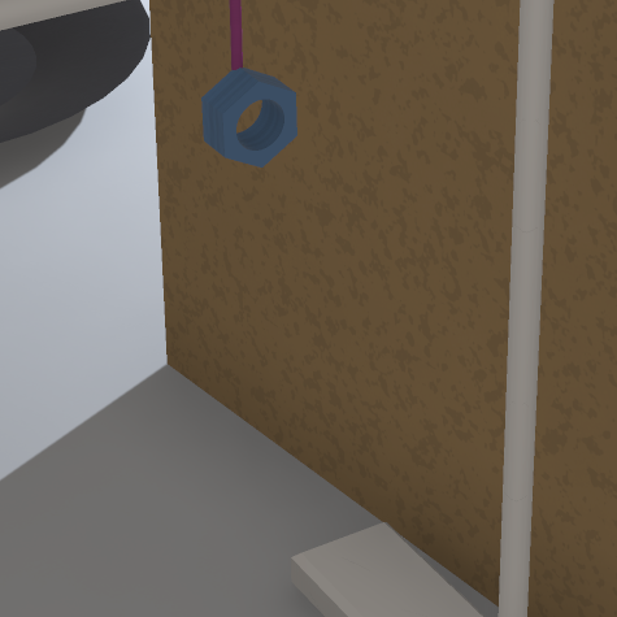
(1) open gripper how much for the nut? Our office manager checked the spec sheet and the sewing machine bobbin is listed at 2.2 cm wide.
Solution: 1.8 cm
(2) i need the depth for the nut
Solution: 45.8 cm
